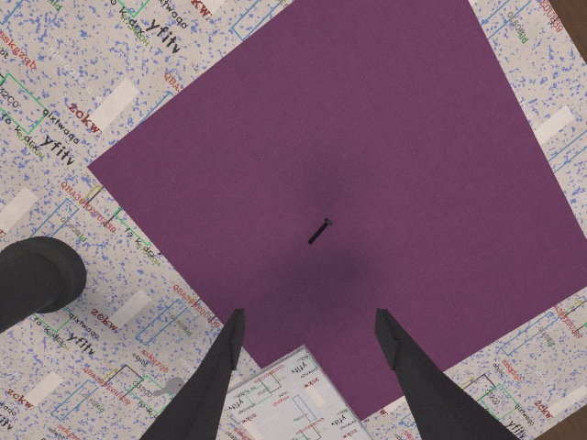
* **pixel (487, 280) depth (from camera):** 0.34m
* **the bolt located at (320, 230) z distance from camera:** 0.32m
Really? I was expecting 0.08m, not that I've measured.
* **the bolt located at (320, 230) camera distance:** 0.32m
